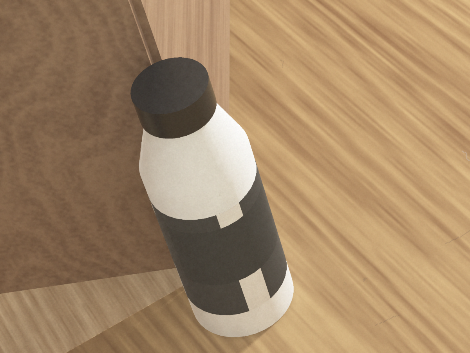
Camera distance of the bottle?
approx. 62.5 cm

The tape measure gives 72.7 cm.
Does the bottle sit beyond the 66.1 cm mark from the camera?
yes

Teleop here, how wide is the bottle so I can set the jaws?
approx. 5.1 cm

